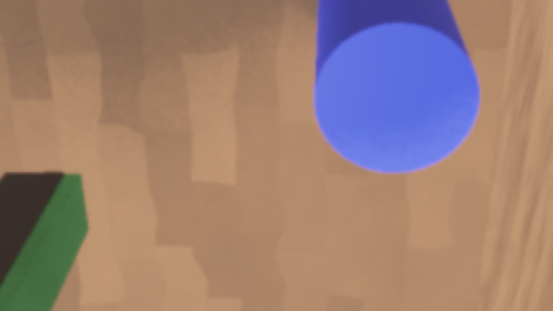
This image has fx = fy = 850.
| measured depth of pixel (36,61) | 26 cm |
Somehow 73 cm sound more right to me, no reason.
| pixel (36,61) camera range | 26 cm |
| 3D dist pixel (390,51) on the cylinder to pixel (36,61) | 14 cm |
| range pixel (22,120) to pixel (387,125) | 15 cm |
